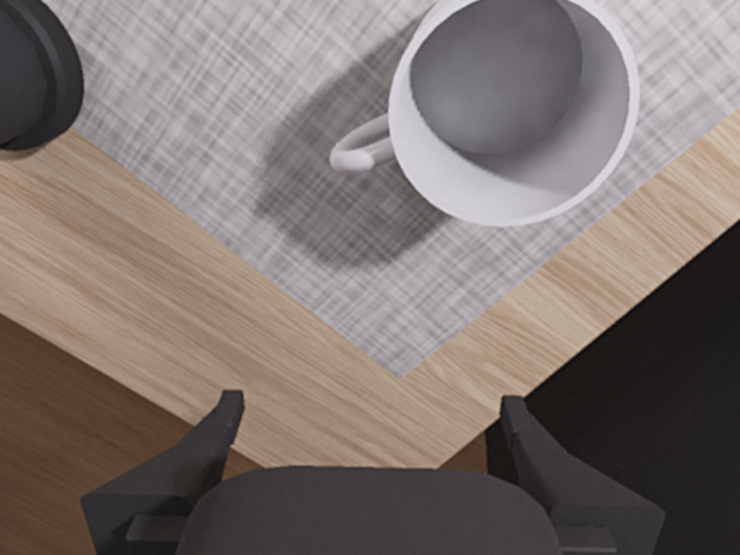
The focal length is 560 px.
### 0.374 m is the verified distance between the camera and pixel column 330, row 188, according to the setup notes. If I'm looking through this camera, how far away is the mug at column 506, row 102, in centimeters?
32.7

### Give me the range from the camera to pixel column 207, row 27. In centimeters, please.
33.3

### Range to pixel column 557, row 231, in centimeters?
36.8

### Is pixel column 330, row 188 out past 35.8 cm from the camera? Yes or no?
Yes.

